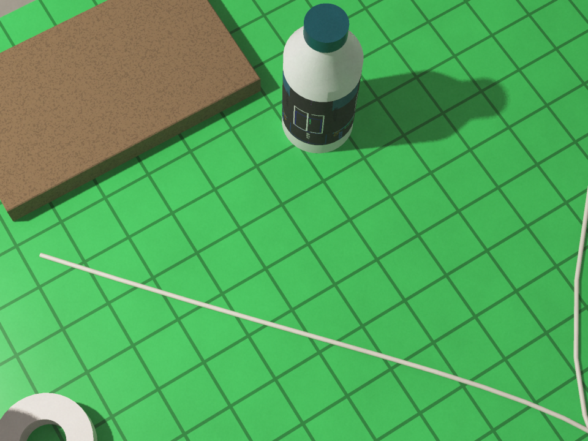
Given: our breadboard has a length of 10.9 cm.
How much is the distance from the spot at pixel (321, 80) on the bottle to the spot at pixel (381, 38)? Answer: about 15.7 cm
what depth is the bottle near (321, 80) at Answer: about 72 cm
